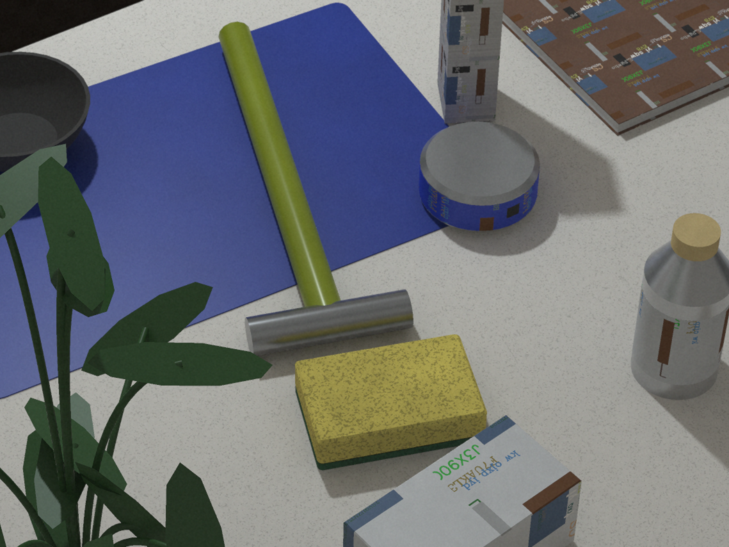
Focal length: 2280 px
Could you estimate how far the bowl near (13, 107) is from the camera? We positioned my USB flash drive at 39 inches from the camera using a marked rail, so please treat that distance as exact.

66.2 inches

